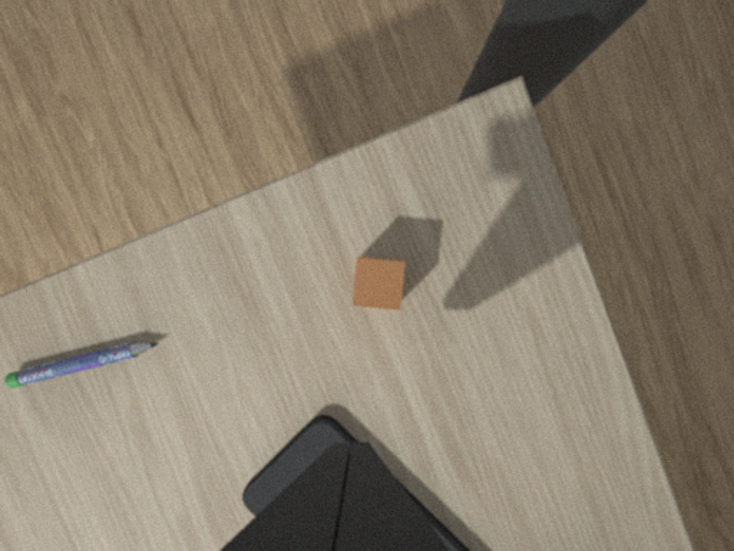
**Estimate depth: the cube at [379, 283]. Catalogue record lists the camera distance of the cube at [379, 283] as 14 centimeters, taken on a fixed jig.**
14 centimeters

